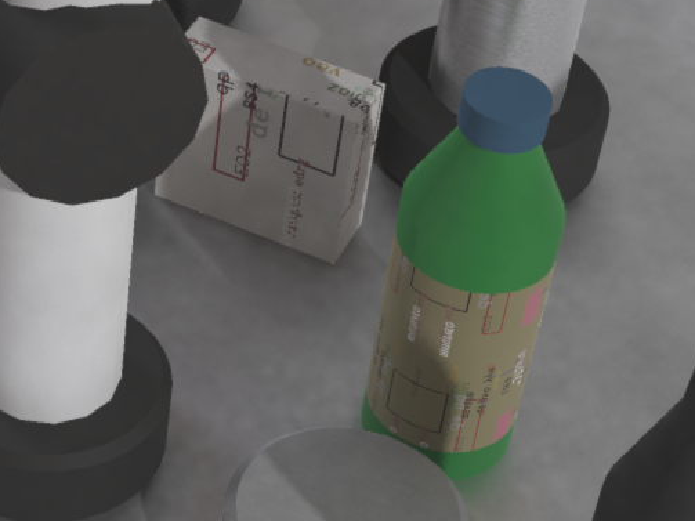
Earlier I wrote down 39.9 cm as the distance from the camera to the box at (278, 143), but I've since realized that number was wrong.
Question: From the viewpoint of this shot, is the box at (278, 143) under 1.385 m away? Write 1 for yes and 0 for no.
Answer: 1

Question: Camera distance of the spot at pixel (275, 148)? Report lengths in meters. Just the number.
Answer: 0.892

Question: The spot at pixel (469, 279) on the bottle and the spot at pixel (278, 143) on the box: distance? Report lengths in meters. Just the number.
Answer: 0.146

